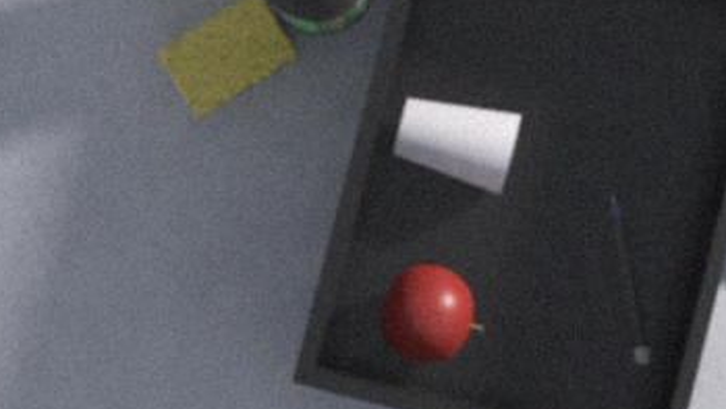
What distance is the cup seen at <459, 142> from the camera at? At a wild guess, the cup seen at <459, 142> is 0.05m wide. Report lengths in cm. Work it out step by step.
Real size ≈ 5.4 cm
Edges: (447, 173), (464, 107)
Size in pixels = √((464 − 447)² + (173 − 107)²) = 68 px
Focal length ≈ 3000 px
Distance from the camera = focal length × real size ÷ size in pixels = 3000 × 5.4 ÷ 68 = 238.2 cm
